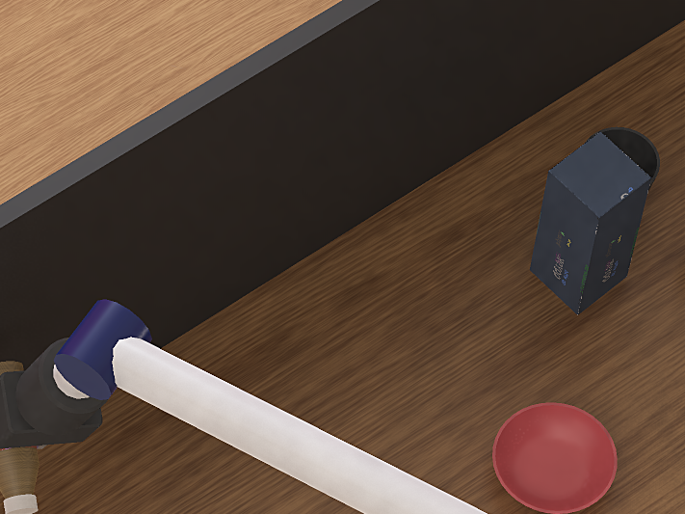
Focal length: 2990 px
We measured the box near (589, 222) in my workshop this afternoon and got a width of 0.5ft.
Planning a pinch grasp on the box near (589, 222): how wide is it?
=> 0.5ft
